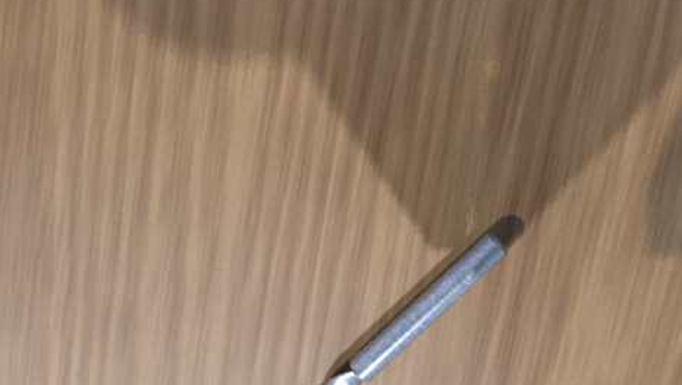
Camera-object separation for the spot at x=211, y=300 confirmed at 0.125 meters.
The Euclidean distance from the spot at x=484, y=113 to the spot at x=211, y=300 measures 0.045 meters.
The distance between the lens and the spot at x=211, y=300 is 0.125 meters.
